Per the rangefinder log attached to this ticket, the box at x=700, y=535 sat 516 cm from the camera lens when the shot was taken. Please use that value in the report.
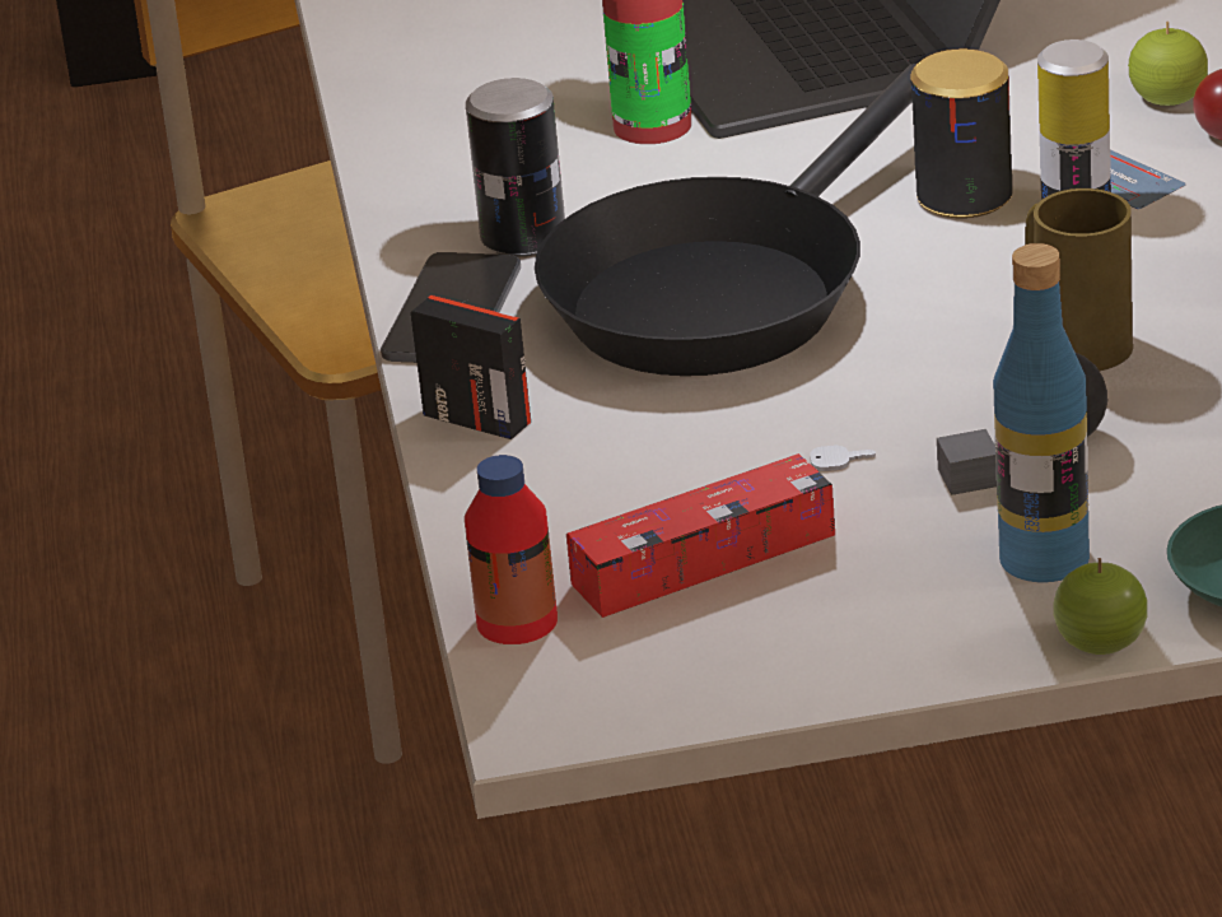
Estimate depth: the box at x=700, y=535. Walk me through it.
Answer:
Depth = 516.0 cm (as stated)
So the depth is 516.0 cm.
